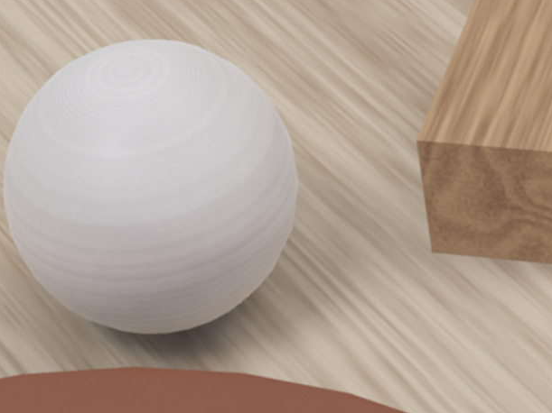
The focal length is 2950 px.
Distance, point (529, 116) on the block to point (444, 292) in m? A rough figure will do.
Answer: 0.04 metres
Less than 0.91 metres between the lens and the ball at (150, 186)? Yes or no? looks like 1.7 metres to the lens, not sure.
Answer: yes
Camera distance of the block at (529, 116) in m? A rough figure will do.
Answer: 0.56 metres
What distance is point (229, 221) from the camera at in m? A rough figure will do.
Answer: 0.54 metres
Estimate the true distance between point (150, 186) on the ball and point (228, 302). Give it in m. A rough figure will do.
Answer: 0.03 metres
